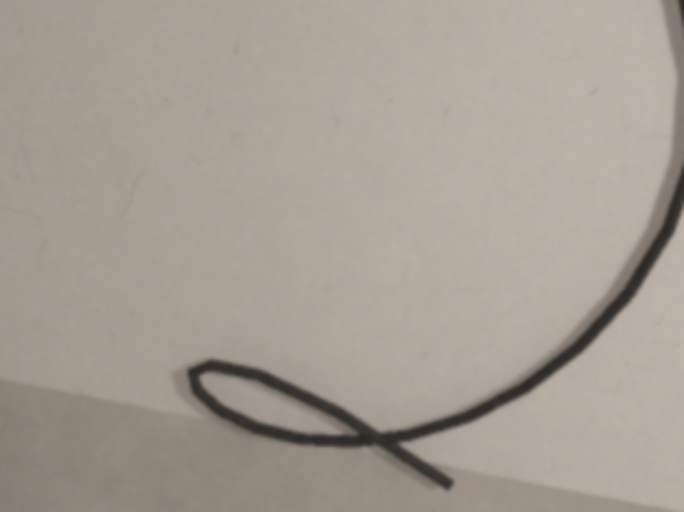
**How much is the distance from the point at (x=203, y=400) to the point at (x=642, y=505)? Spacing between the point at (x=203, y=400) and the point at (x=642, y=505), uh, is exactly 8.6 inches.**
8.6 inches

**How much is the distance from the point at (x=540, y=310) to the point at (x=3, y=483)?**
11 inches

